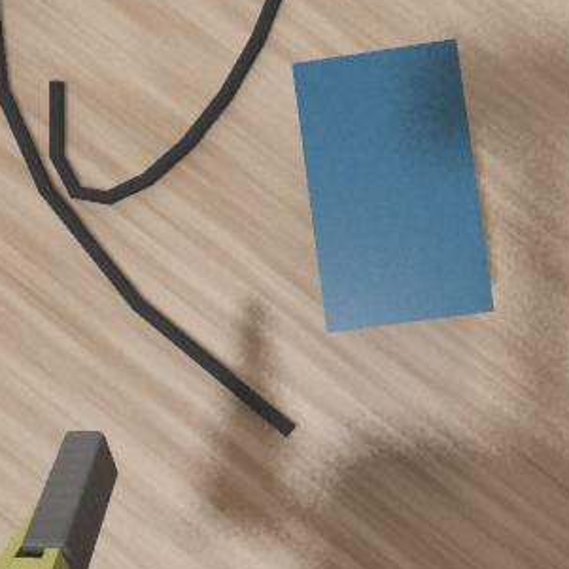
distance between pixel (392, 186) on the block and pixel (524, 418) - 4 inches
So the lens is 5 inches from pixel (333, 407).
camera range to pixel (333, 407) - 5 inches
